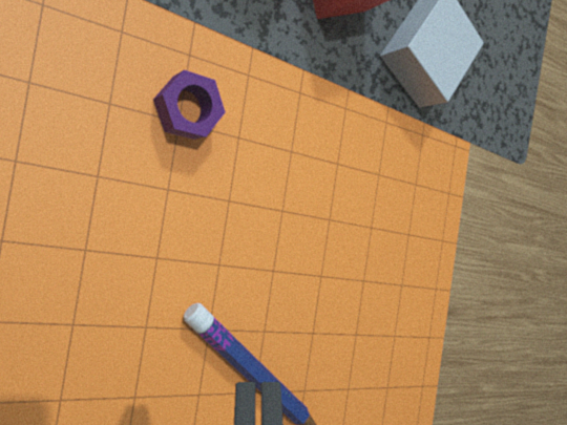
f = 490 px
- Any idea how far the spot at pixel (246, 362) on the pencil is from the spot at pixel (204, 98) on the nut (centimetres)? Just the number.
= 12.5
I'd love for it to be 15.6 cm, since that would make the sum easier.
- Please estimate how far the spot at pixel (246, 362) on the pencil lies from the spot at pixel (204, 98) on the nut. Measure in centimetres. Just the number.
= 12.5
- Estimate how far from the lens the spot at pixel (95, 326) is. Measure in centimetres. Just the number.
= 20.6
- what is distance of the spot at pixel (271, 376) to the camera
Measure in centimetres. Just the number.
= 24.6
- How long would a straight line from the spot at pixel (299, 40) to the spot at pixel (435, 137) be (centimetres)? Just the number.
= 11.3
